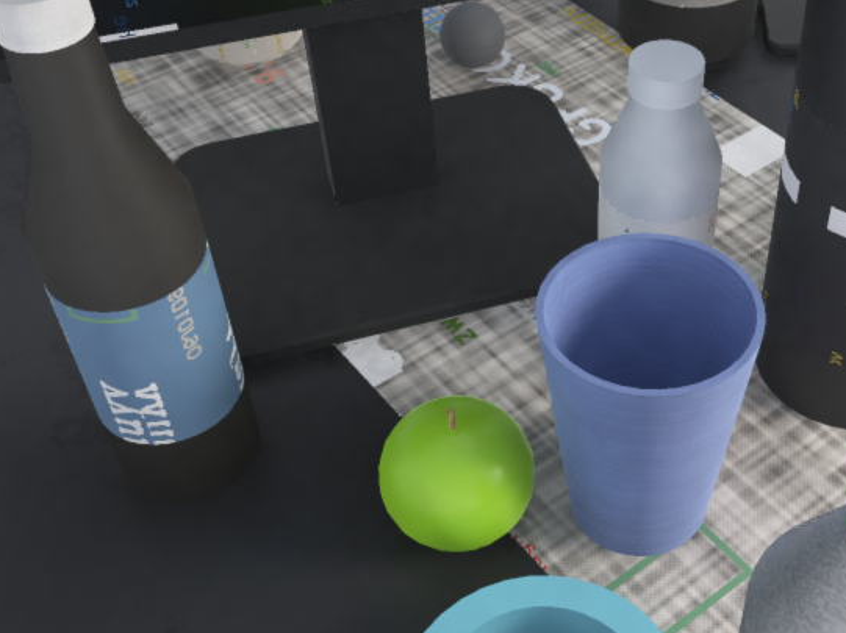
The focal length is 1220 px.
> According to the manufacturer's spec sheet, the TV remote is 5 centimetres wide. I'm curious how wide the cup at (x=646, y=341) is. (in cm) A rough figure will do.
About 7 centimetres.
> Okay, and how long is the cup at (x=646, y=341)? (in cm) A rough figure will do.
About 12 centimetres.
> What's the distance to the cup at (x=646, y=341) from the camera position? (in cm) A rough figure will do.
About 50 centimetres.
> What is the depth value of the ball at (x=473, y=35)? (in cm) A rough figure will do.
About 72 centimetres.
